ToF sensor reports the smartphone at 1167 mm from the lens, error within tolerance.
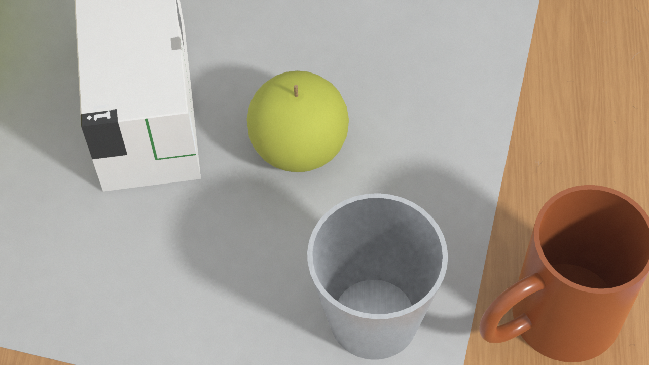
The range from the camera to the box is 769 mm.
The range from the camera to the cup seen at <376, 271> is 782 mm.
